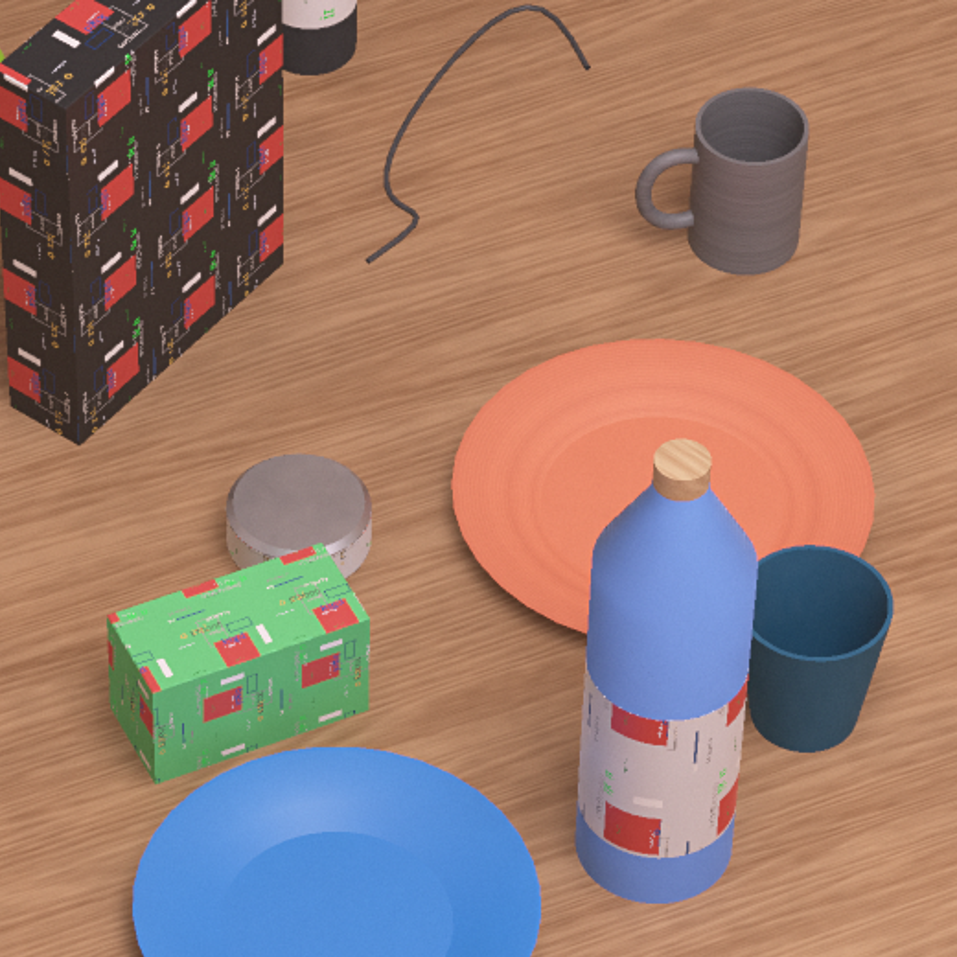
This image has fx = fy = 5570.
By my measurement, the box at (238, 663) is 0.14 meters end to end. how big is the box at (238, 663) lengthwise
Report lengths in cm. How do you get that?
Actual size ≈ 14.0 cm (as stated)
Answer: 14.0 cm
